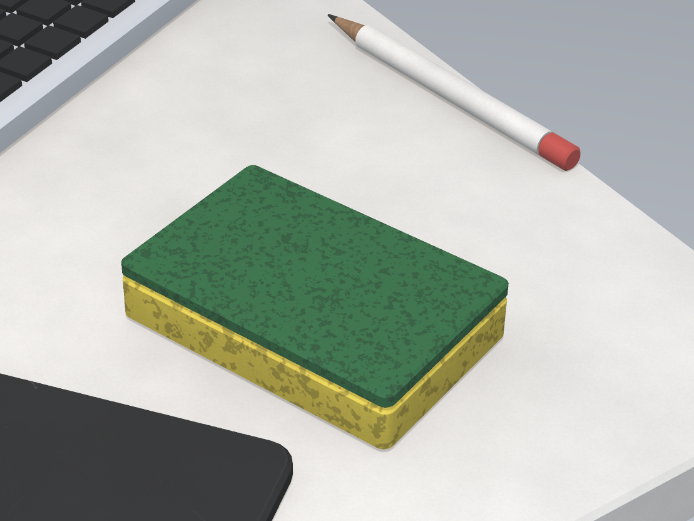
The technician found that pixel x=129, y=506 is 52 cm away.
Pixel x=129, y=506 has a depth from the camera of 52 cm.
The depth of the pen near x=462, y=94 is 69.9 cm.
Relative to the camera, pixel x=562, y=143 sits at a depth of 67 cm.
